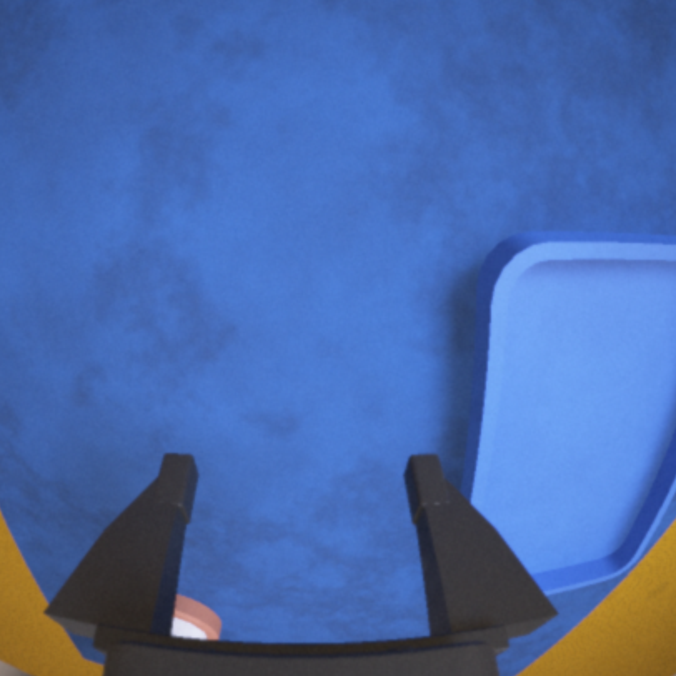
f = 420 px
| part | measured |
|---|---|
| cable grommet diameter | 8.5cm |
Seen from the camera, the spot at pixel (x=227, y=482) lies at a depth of 24.9cm.
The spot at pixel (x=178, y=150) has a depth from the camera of 16.9cm.
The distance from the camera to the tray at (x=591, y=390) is 21.8cm.
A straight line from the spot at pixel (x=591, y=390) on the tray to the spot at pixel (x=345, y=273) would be 15.8cm long.
